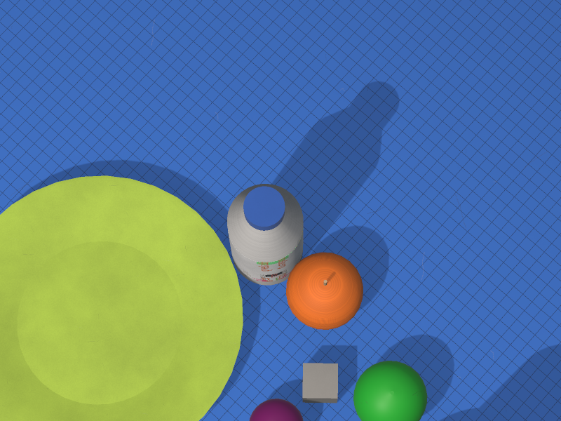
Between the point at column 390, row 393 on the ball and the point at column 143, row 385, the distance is 0.2 m.
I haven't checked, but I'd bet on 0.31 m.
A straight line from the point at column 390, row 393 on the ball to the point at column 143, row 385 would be 0.2 m long.
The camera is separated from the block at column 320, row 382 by 1.42 m.
